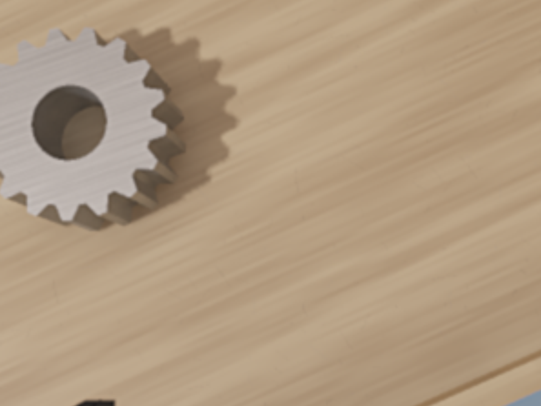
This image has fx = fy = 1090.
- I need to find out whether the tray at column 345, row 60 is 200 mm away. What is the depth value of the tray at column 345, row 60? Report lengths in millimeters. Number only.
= 258
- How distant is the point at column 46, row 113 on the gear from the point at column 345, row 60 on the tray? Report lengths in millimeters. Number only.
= 70
